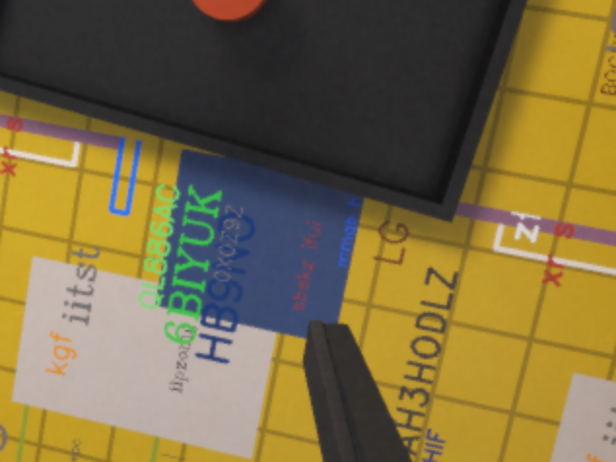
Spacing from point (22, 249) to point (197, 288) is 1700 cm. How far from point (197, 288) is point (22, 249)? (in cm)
About 11.3 cm, going by the photo. Is 1700 cm a typo?
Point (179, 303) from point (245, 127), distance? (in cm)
11.8 cm
